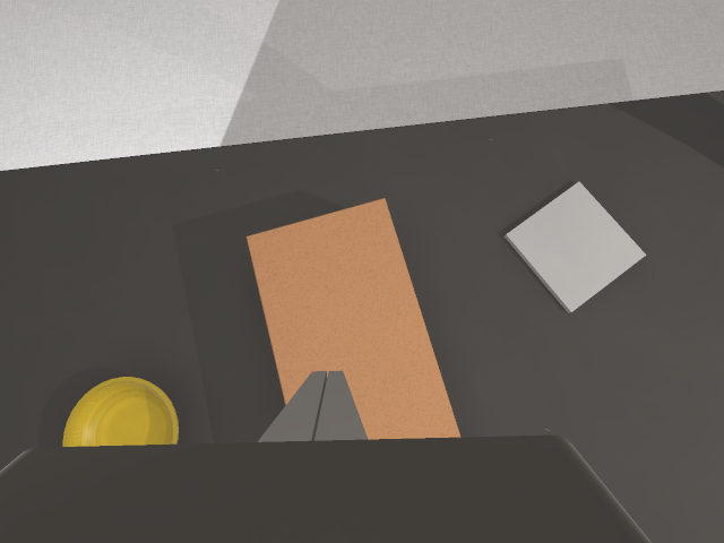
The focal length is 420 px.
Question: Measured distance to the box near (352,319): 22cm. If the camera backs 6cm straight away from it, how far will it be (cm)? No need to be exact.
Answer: 28cm.

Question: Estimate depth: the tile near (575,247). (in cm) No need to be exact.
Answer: Around 27cm.

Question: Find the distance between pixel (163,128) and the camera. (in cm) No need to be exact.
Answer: Around 89cm.

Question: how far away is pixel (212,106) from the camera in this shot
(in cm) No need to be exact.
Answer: Around 90cm.

